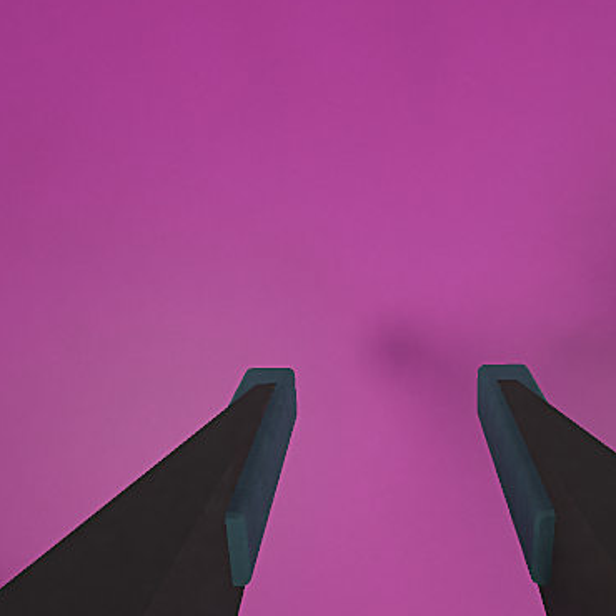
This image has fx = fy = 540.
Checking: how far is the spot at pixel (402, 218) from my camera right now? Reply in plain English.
I'd say 0.146 meters.

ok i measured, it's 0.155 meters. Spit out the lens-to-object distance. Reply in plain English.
The depth is 0.155 meters.

